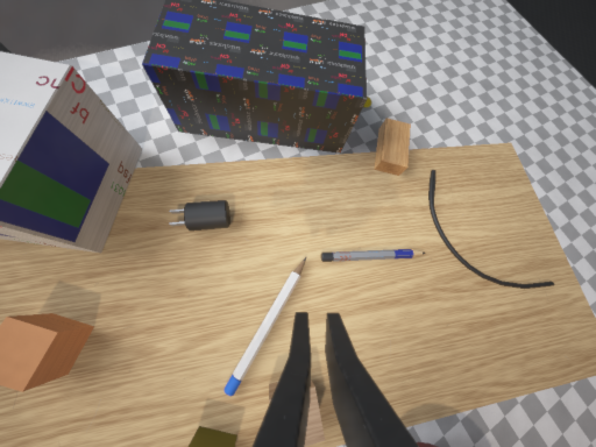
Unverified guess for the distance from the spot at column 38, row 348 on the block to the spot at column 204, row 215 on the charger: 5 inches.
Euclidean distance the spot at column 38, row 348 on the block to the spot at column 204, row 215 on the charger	6 inches
